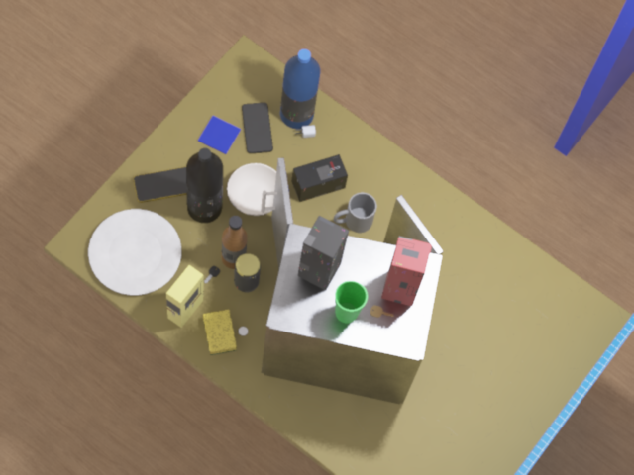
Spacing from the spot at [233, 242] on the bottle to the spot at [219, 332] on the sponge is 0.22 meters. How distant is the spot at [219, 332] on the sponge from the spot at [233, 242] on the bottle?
It's 0.22 meters, as stated.
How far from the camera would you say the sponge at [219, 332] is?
3.62 meters.
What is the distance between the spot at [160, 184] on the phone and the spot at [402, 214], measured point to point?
Straight line: 0.67 meters.
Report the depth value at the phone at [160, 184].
Depth: 3.78 meters.
